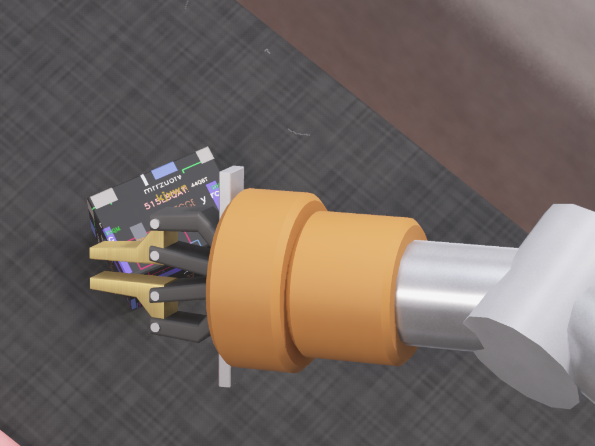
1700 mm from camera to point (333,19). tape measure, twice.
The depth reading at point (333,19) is 1700 mm.
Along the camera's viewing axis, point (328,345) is 958 mm out.
